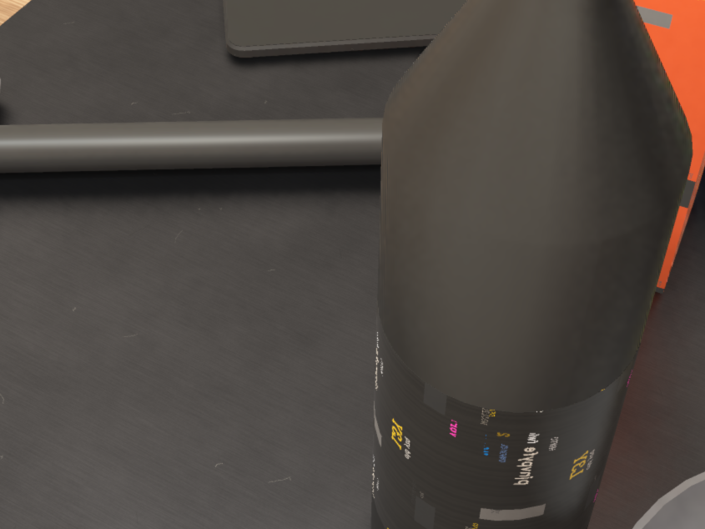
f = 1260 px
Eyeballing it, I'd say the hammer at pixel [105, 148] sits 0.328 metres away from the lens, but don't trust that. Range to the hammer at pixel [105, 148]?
Roughly 0.651 metres.
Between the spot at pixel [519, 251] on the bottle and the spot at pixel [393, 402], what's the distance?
Roughly 0.108 metres.
